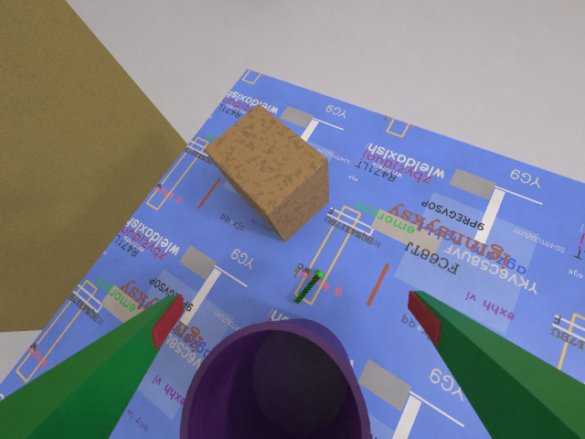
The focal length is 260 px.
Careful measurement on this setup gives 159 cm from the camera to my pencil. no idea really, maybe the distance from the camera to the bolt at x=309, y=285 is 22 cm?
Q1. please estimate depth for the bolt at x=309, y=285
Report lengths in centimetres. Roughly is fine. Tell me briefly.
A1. Approximately 18 cm.

